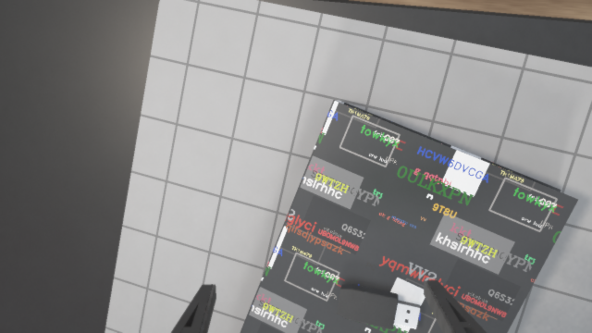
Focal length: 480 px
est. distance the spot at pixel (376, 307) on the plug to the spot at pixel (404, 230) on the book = 4.3 centimeters
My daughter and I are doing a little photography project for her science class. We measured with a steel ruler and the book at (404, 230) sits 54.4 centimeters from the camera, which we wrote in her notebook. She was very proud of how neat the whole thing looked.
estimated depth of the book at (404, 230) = 54.4 centimeters
